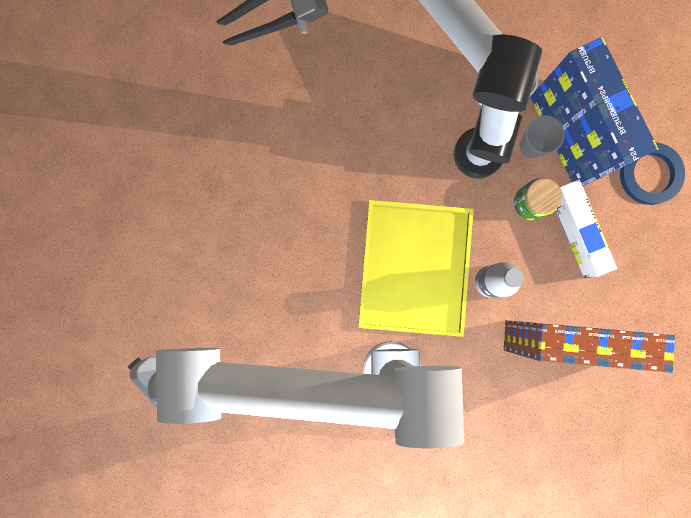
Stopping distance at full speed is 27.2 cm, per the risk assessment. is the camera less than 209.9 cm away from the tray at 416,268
Yes.
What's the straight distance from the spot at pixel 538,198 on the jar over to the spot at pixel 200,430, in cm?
~74.6 cm.
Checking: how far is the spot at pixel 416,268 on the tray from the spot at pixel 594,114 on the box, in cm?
~43.8 cm.
